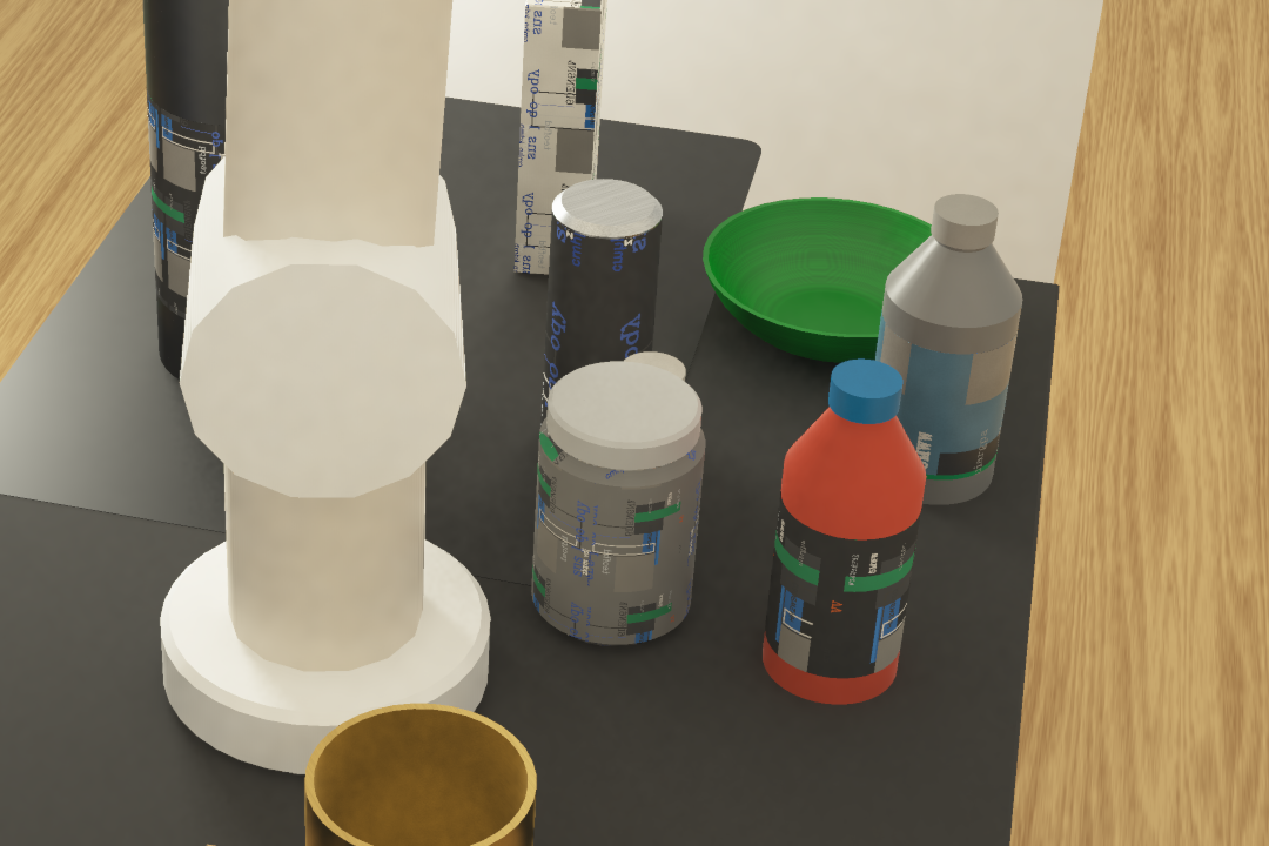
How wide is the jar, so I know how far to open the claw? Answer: Roughly 0.072 m
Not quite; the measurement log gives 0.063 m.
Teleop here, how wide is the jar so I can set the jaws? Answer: 0.063 m
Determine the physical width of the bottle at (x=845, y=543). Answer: Roughly 0.052 m
